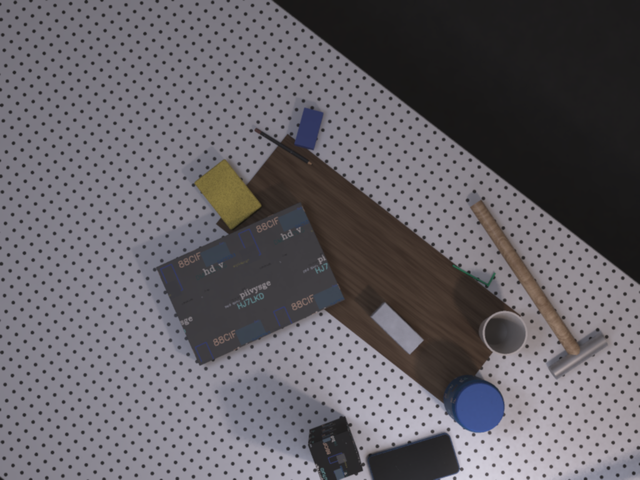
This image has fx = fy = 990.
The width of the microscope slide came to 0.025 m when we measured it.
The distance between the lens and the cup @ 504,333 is 1.79 m.
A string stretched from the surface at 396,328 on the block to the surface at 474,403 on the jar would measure 0.19 m.
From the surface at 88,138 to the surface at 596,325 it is 0.99 m.
